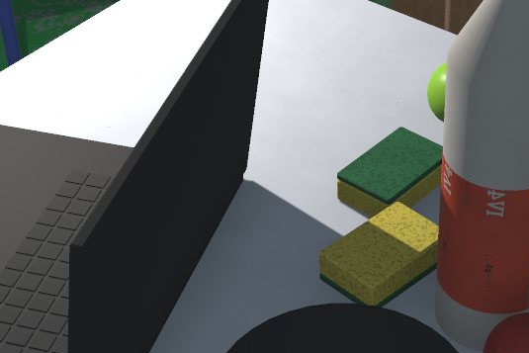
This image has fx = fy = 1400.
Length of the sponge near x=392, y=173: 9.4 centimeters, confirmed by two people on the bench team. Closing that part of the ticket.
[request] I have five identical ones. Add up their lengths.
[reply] 47 centimeters
